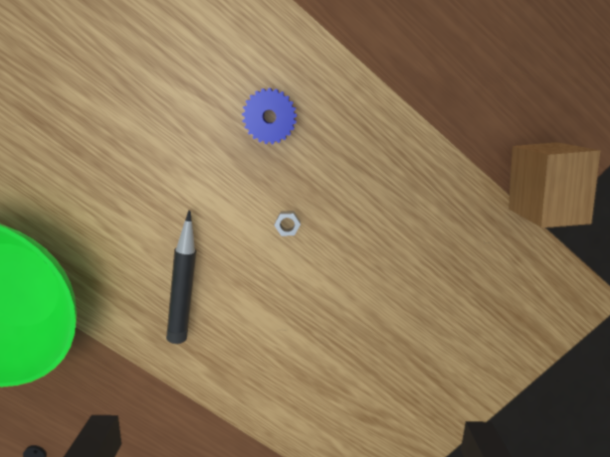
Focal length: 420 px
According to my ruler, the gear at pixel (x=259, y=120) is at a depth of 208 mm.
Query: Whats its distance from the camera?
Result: The gear at pixel (x=259, y=120) has a depth from the camera of 208 mm.
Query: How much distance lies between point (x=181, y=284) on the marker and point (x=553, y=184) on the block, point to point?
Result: The segment joining point (x=181, y=284) on the marker and point (x=553, y=184) on the block has a length of 194 mm.
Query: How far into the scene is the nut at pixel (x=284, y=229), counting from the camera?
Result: The nut at pixel (x=284, y=229) sits 230 mm from the camera.
